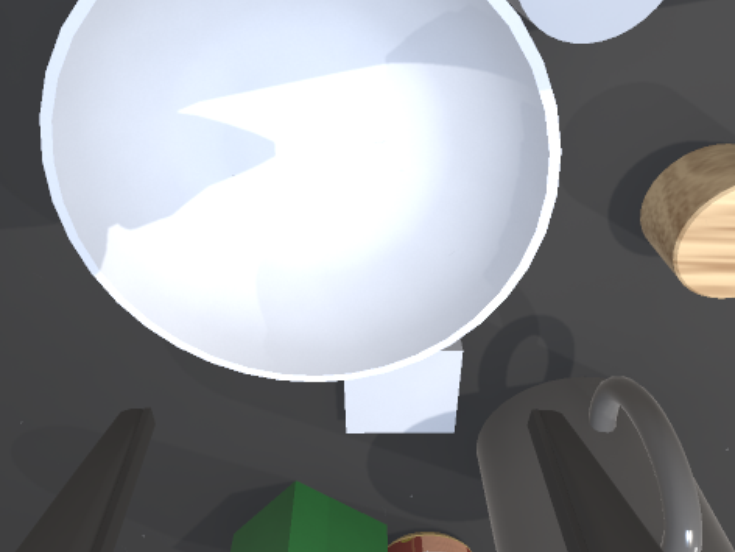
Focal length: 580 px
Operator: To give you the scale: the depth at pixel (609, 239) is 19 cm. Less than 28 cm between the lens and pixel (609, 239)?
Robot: yes
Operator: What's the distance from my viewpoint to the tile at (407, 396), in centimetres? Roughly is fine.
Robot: 22 cm
